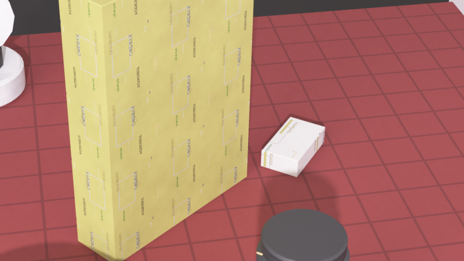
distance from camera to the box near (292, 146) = 44.8 in
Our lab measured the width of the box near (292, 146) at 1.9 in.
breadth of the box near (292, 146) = 1.9 in
